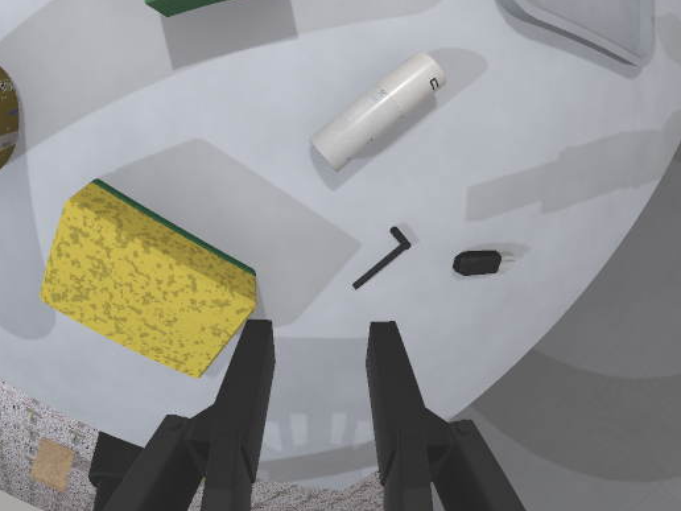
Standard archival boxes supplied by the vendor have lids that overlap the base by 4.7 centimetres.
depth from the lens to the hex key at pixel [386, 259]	20.2 centimetres
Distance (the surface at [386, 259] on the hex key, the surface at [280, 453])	23.6 centimetres
